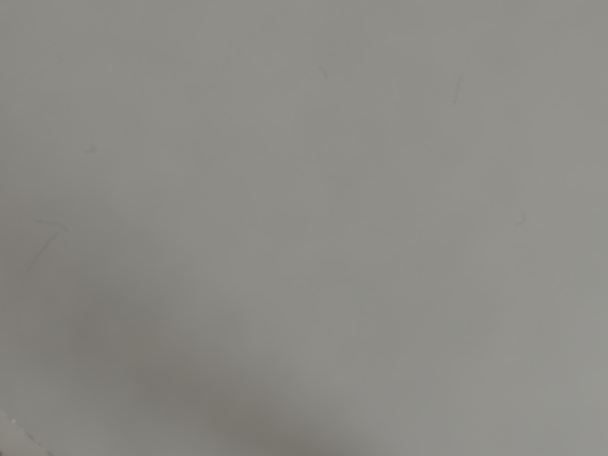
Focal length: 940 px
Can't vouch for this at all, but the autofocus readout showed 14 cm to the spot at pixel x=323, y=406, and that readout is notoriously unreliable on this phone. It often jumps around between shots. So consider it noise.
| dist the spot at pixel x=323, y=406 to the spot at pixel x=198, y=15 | 7 cm |
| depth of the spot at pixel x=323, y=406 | 17 cm |
